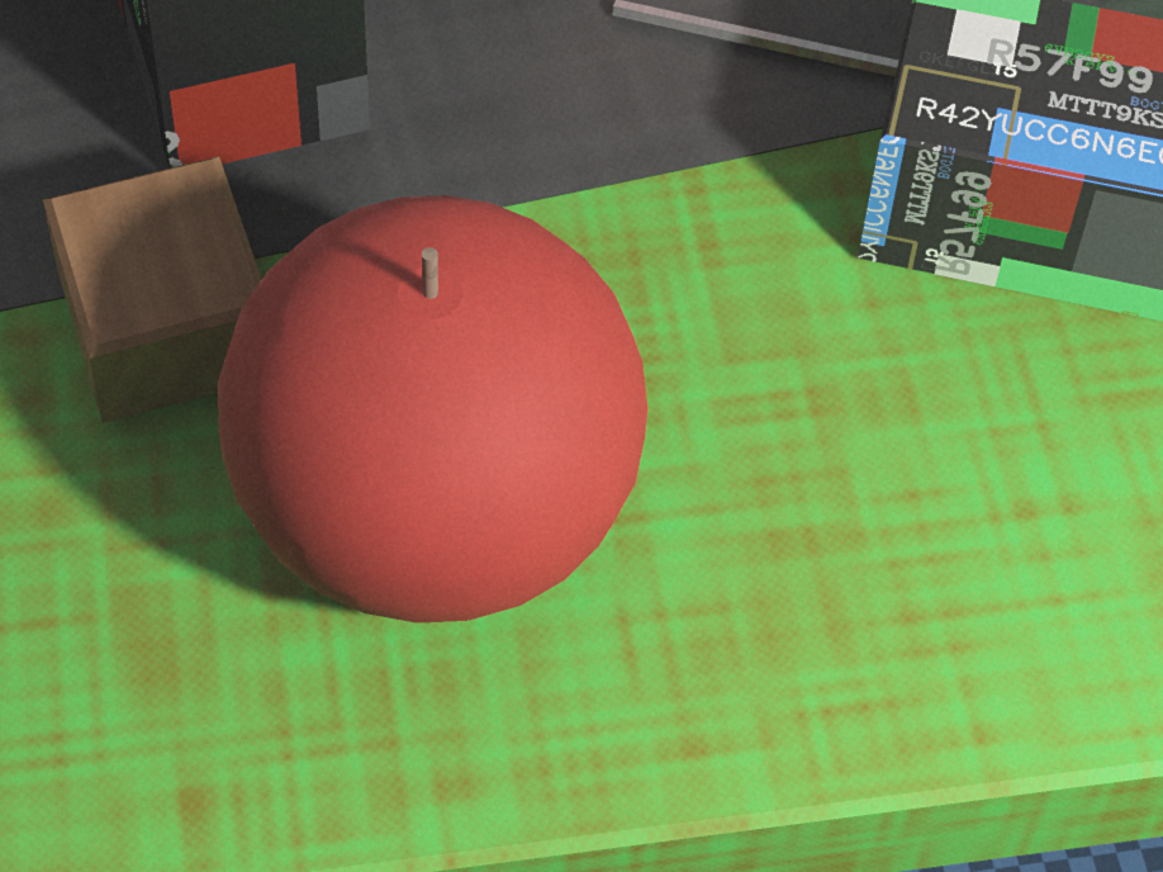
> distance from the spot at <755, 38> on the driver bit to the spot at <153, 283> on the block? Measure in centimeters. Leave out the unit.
13.8
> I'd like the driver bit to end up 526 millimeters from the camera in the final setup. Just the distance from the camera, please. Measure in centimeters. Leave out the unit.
55
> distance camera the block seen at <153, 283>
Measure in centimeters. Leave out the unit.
48.8
